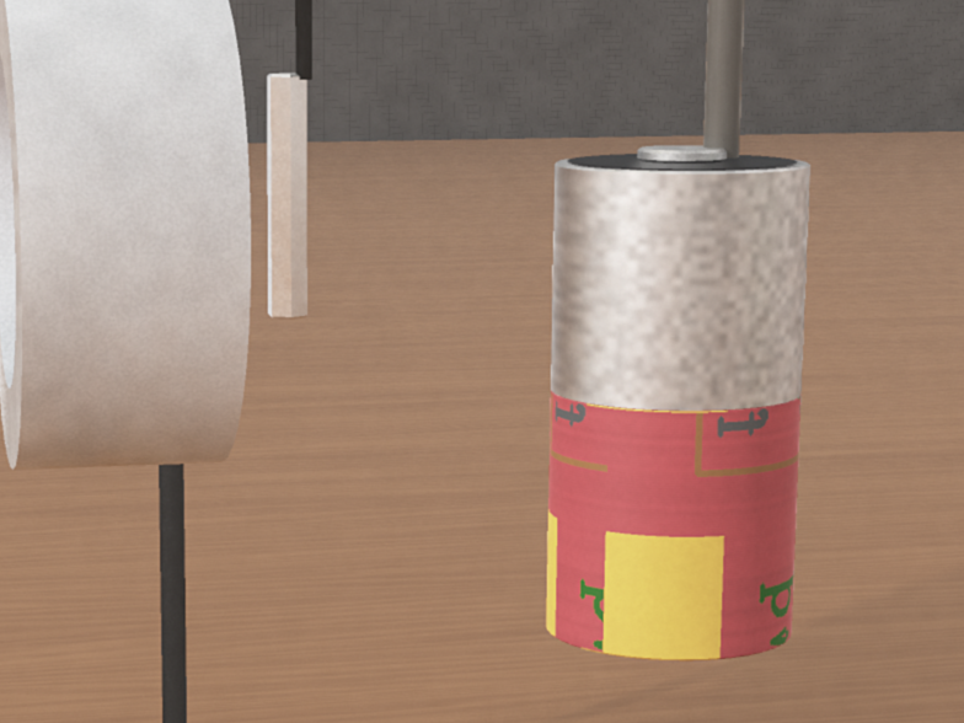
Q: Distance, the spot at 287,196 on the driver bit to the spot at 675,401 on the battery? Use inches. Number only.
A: 9.1
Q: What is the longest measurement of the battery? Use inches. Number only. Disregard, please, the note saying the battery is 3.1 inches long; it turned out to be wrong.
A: 2.1
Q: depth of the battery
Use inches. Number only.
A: 10
